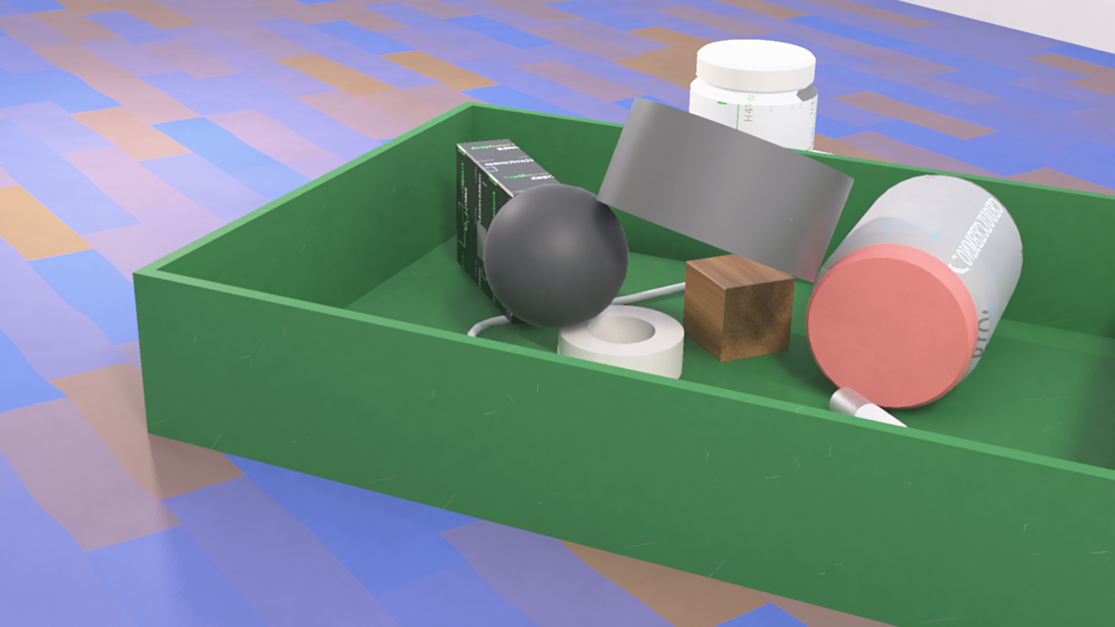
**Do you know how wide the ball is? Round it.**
6 cm.

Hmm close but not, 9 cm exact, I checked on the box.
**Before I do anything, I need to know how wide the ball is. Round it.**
9 cm.

